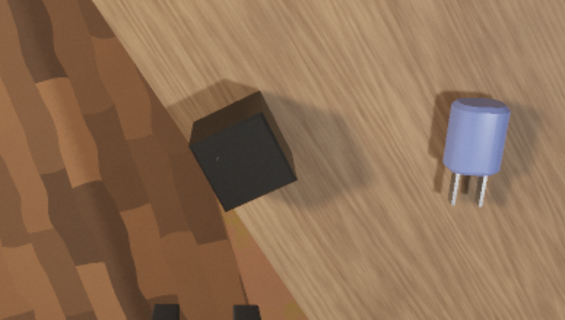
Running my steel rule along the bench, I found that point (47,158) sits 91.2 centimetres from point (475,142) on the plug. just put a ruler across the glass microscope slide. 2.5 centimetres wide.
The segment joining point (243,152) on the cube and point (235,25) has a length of 6 centimetres.
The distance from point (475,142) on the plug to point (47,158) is 91.2 centimetres.
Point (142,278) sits 118.7 centimetres from the camera.
